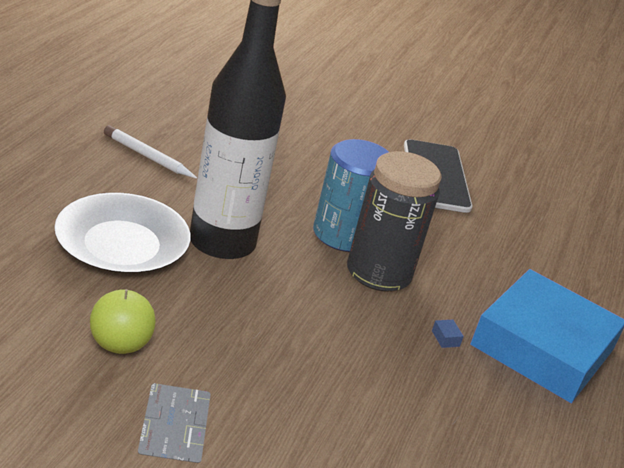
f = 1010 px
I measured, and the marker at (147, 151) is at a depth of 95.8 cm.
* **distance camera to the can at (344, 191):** 86.4 cm
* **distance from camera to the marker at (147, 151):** 95.8 cm
